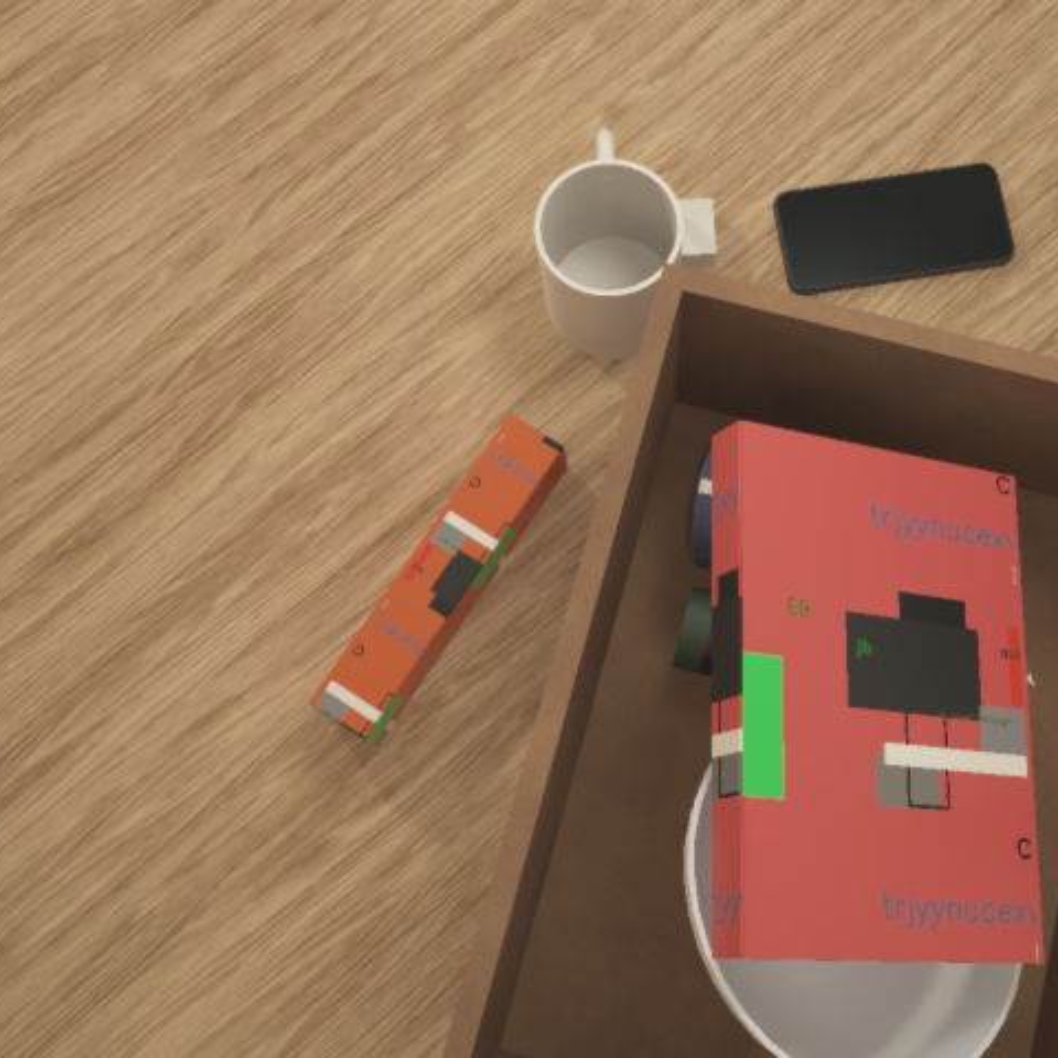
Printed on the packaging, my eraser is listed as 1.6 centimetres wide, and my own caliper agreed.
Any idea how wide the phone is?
Somewhere near 6.7 centimetres.
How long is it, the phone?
I make the phone about 14 centimetres.
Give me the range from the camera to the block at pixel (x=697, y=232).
87.7 centimetres.
